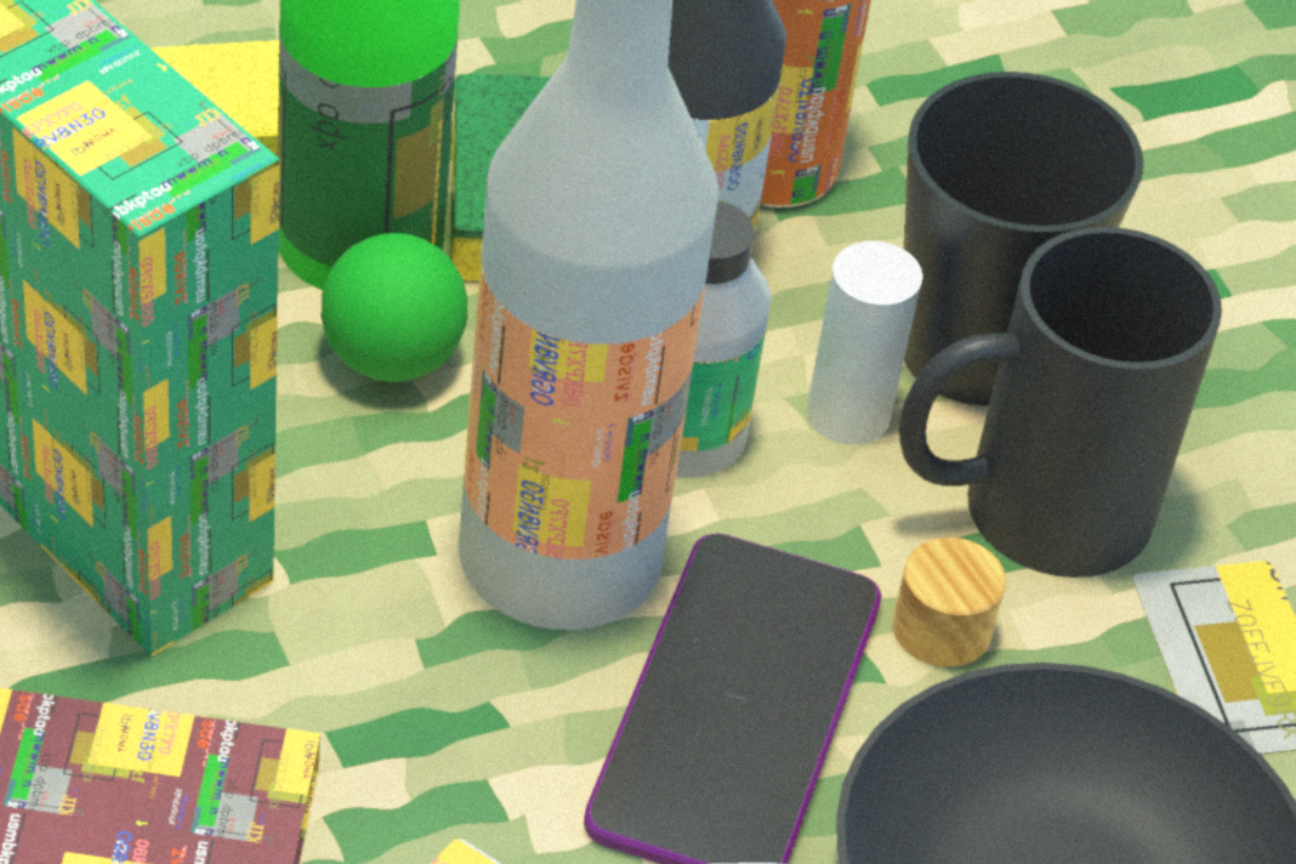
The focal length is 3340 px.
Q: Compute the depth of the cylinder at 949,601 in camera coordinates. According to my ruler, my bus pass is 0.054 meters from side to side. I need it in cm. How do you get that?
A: Actual size ~ 3.6 cm
Edges: (899, 589), (997, 614)
Apparent size = sqrt((997 - 899)**2 + (614 - 589)**2) = 101 px
Distance from the camera = focal length * actual size / apparent size = 3340 * 3.6 / 101 = 119.0 cm
